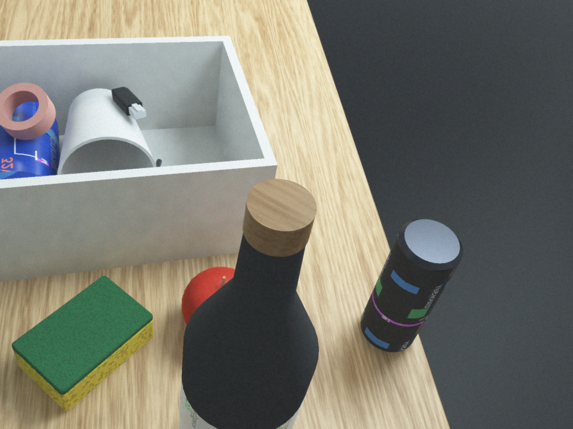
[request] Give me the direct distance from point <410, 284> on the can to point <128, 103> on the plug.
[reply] ~0.317 m
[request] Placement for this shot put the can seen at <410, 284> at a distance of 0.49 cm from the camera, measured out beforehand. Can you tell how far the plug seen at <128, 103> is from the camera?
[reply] ~0.598 m
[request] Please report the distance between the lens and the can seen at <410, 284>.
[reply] Roughly 0.494 m. The 0.49 cm figure must have the wrong number or unit.
